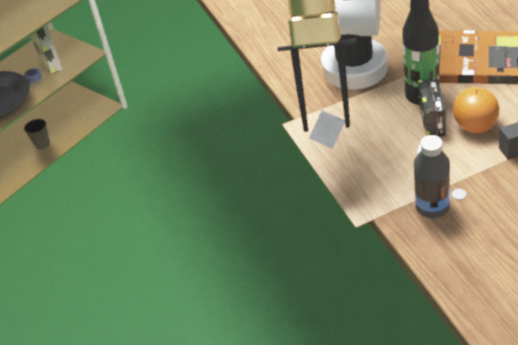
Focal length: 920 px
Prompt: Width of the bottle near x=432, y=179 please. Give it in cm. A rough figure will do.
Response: I'd estimate 5 cm.

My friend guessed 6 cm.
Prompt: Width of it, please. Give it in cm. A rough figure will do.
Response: Maybe 5 cm.

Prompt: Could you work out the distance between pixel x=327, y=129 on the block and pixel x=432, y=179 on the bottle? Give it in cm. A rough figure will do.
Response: Just about 17 cm.

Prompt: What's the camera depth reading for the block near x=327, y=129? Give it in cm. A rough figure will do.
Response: Maybe 135 cm.

